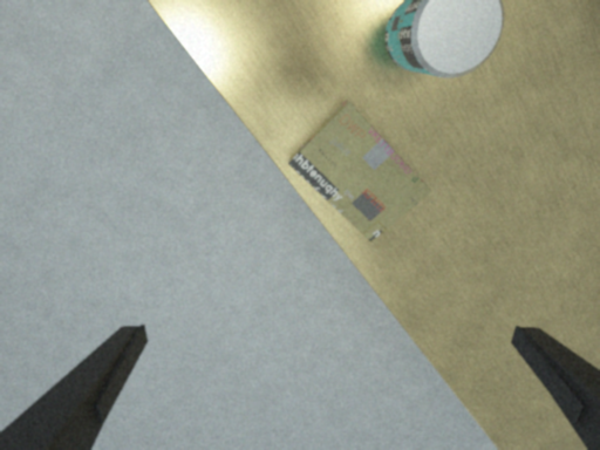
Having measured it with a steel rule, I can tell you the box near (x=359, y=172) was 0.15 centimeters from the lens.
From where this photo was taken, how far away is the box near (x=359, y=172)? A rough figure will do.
It looks closer to 43 centimeters, so I'd double-check that 0.15 centimeters.
